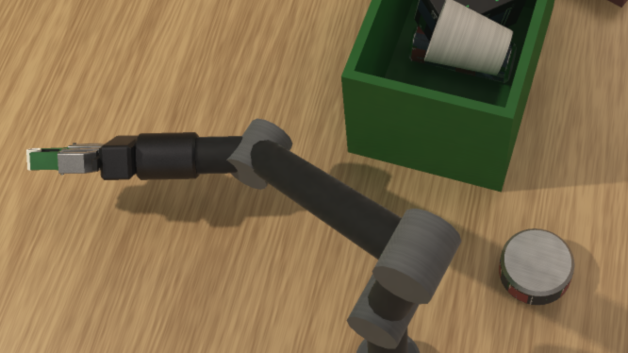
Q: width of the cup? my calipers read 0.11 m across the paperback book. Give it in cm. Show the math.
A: Depth ≈ 123.6 cm
Opposite edges: (434, 28), (505, 54)
Size in the image = √((505 - 434)² + (54 - 28)²) = 76 px
Focal length ≈ 1070 px
True size = depth · size in the image / focal length = 123.6 · 76 / 1070 = 8.8 cm
